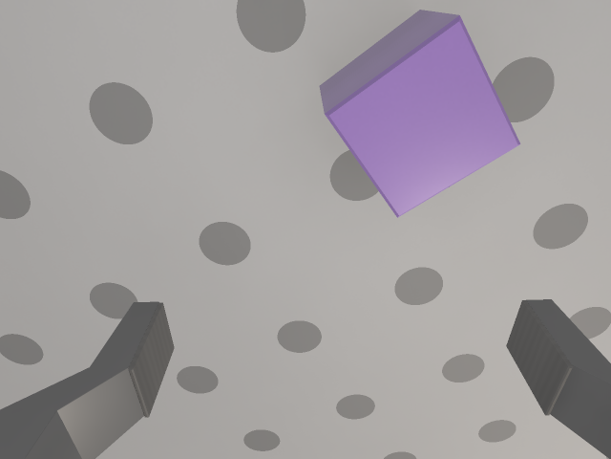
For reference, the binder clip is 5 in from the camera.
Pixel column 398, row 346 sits 6.7 in from the camera.
